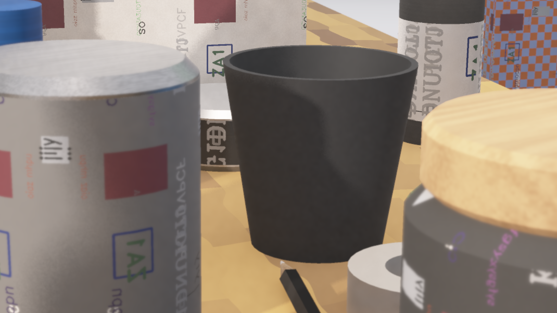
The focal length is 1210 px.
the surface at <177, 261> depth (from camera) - 12.9 inches.
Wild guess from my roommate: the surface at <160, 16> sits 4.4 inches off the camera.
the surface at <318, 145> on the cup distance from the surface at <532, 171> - 11.4 inches.
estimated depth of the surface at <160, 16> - 28.7 inches.
